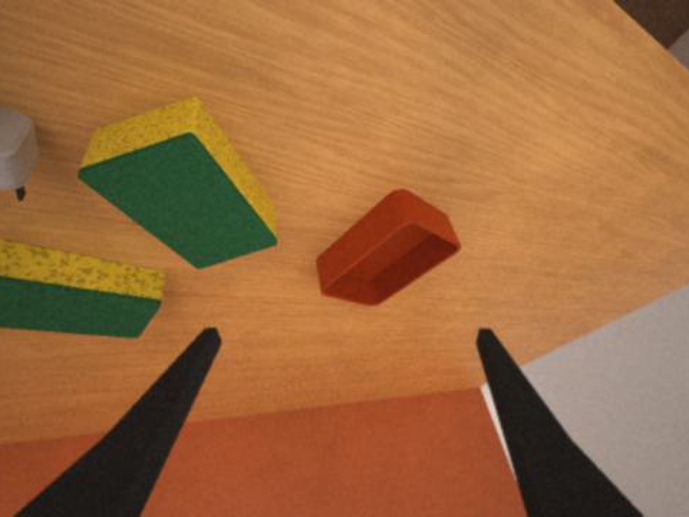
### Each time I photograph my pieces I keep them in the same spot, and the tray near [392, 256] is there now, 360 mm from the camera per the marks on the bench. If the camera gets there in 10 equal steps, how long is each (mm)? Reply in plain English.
It works out to 36 mm.

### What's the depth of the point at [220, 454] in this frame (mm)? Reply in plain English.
Along the camera's viewing axis, the point at [220, 454] is 738 mm out.

